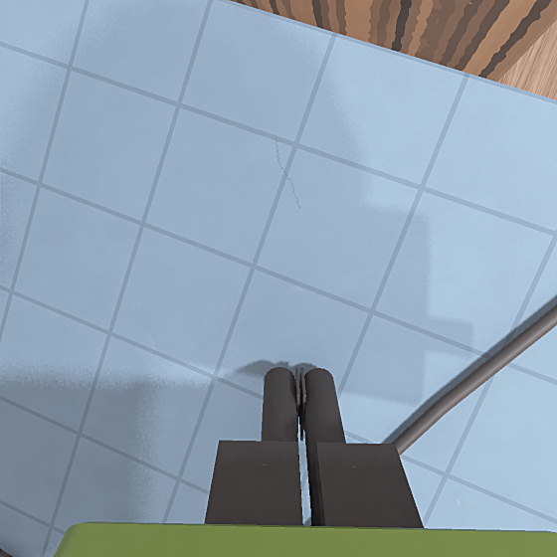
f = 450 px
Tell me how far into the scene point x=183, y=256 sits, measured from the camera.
18 centimeters
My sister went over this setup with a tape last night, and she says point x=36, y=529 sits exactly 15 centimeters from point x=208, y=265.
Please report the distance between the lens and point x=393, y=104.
16 centimeters
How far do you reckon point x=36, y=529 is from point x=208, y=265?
15 centimeters
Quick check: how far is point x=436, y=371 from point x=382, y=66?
11 centimeters
